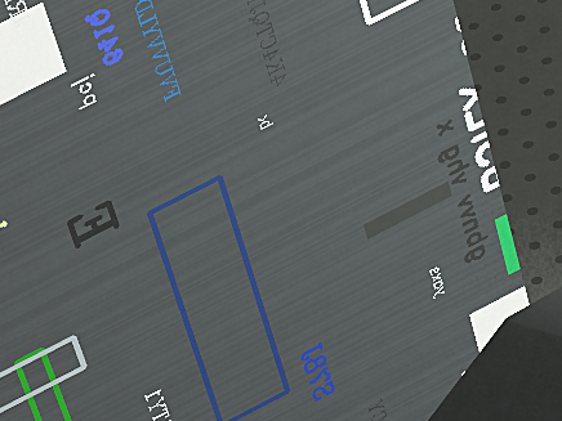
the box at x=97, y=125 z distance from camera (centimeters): 93.7
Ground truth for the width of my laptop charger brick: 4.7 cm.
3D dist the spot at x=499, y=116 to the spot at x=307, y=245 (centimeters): 18.7
